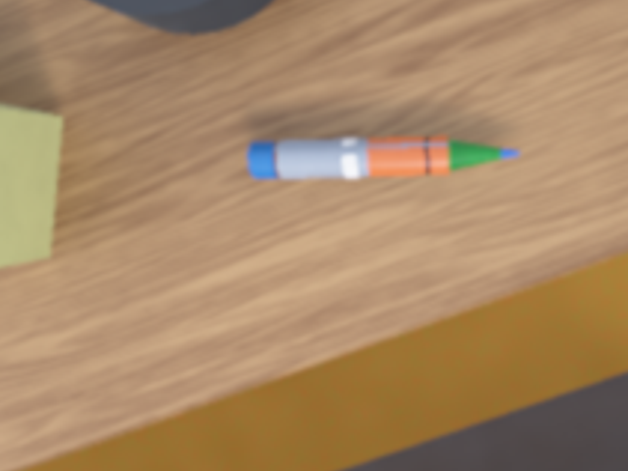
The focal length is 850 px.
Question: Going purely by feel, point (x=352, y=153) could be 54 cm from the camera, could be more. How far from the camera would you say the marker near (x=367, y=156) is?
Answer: 36.3 cm

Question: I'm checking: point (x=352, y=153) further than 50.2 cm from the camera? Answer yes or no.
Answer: no

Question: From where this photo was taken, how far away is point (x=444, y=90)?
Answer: 37 cm

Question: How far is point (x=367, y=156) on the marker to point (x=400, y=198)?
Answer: 2.6 cm

